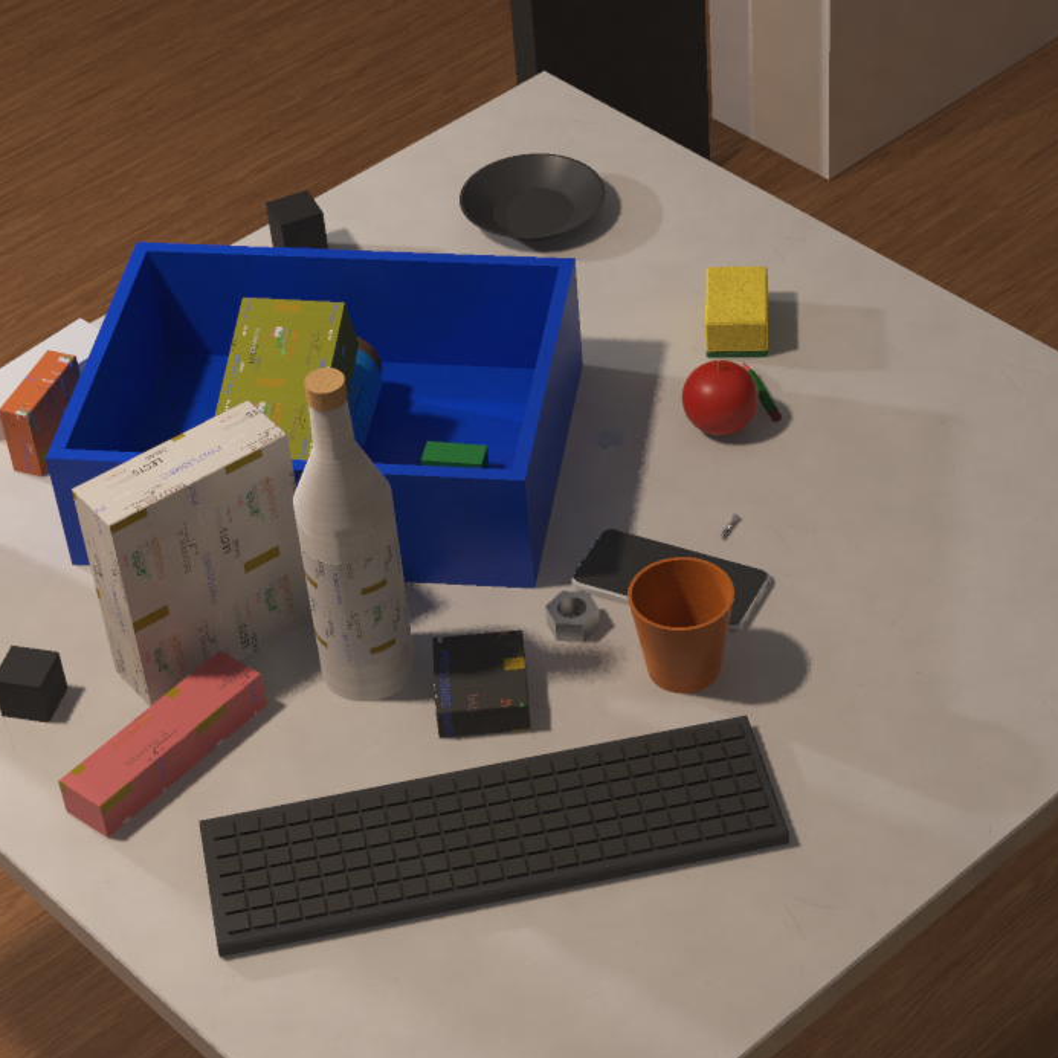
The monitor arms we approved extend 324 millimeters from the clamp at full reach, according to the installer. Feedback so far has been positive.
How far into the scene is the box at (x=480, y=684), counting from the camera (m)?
Around 2.2 metres.
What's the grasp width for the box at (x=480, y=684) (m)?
Around 0.07 metres.
